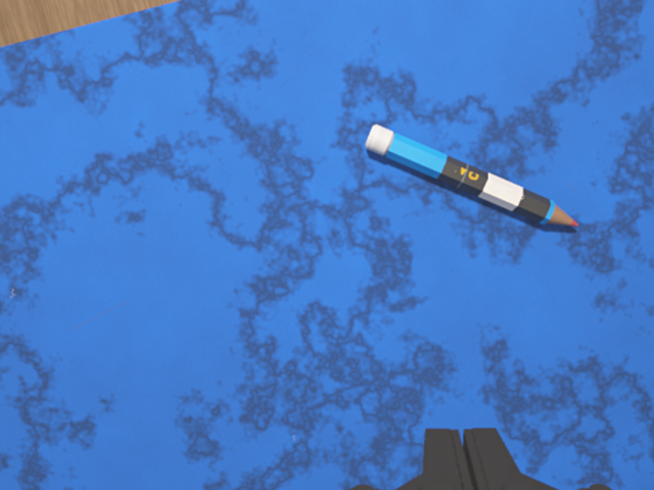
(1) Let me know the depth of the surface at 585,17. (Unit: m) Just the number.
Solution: 0.25
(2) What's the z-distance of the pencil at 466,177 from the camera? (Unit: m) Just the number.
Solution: 0.25
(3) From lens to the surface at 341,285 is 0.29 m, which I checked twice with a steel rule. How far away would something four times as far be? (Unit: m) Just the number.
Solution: 1.16
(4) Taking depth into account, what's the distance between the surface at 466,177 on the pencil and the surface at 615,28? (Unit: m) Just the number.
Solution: 0.09
